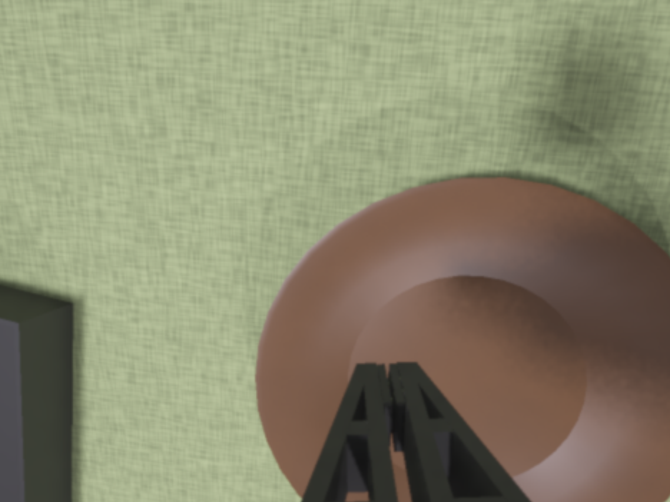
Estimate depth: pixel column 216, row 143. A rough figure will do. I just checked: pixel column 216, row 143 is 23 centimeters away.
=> The z-distance from the camera to pixel column 216, row 143 is 23 centimeters.
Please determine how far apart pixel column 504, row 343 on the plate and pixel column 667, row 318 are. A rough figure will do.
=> As the crow flies, pixel column 504, row 343 on the plate to pixel column 667, row 318 is 8 centimeters.
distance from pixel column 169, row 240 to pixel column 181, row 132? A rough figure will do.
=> Going straight from pixel column 169, row 240 to pixel column 181, row 132 covers 6 centimeters.
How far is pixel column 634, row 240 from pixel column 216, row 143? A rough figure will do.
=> Pixel column 634, row 240 and pixel column 216, row 143 are 22 centimeters apart.
